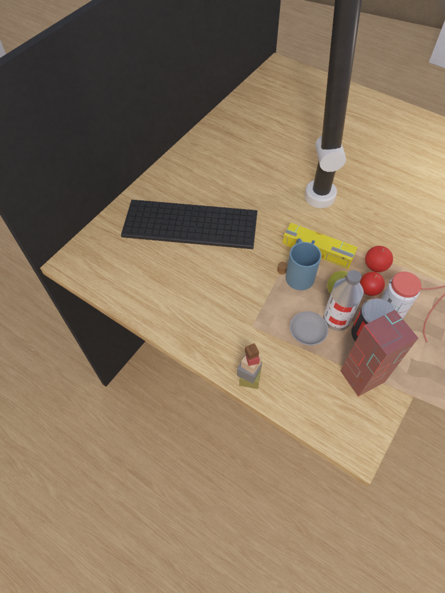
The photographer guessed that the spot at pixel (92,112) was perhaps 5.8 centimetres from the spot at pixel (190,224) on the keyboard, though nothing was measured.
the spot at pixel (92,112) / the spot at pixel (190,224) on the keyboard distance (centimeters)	36.6
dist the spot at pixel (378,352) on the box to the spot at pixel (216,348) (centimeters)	37.8
